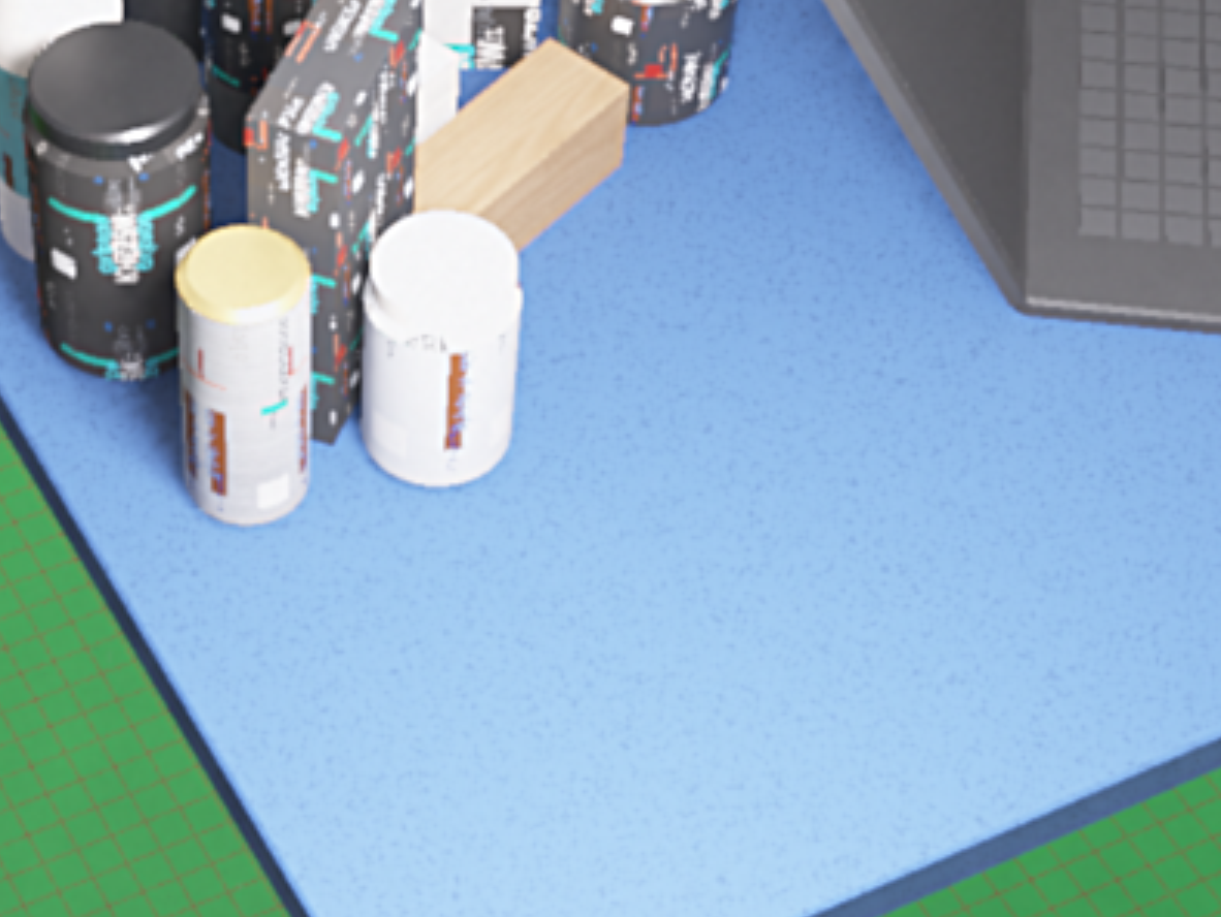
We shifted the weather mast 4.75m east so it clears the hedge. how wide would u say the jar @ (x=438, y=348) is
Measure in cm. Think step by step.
Depth ≈ 142.8 cm
Endpoints: (365, 342), (516, 353)
Apparent span = √((516 - 365)² + (353 - 342)²) = 151 px
Focal length ≈ 3480 px
Physical span = depth × apparent span / focal length = 142.8 × 151 / 3480 = 6.2 cm
